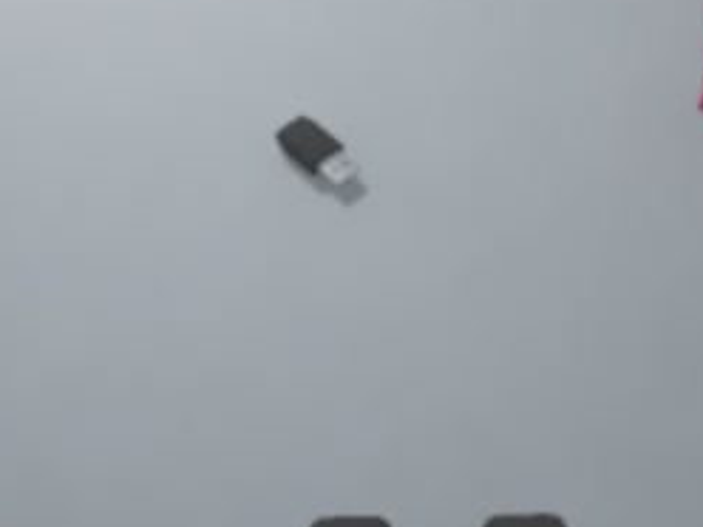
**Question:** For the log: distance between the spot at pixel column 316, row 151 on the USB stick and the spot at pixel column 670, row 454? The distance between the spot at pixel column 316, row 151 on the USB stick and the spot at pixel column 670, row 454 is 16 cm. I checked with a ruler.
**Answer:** It's 16 cm, as stated.

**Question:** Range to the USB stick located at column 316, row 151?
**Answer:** Depth: 31.5 cm.

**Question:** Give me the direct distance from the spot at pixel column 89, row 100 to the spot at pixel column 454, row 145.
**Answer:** It comes to 15.6 cm.

